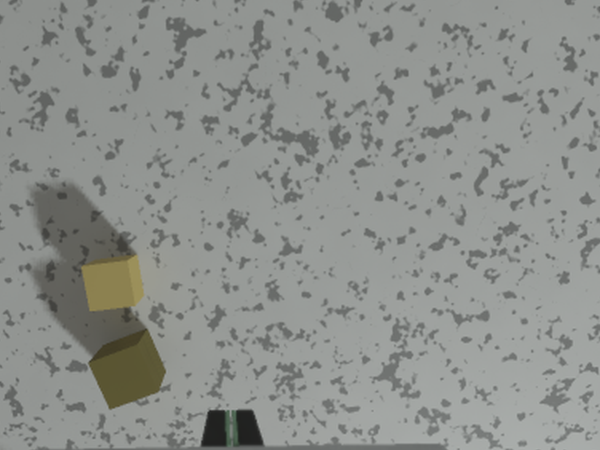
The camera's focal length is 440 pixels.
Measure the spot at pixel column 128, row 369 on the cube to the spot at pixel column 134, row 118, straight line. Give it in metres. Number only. 0.154
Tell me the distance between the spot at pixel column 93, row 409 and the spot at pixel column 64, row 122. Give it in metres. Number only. 0.192
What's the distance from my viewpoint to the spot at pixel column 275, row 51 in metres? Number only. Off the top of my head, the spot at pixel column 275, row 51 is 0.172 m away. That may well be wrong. 0.276
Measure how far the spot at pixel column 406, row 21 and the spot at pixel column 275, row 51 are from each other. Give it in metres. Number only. 0.078
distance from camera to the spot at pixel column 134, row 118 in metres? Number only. 0.264
